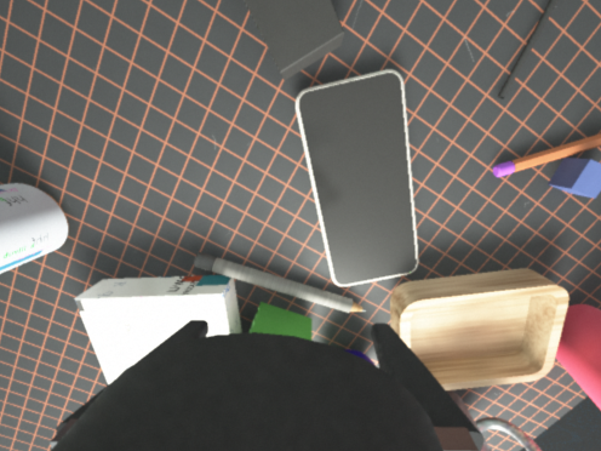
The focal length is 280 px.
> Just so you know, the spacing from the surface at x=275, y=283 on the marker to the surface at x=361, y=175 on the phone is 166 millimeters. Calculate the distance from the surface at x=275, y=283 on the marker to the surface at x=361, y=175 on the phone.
166 millimeters
